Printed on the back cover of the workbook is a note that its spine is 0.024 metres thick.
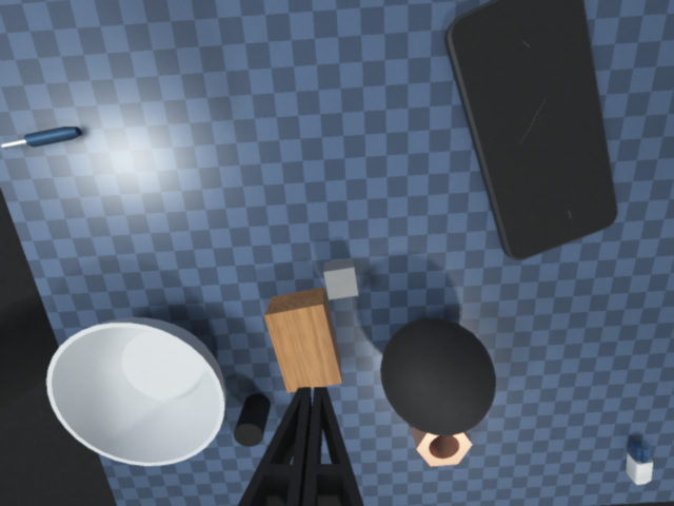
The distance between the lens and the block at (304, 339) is 0.22 metres.
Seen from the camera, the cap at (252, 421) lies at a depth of 0.24 metres.
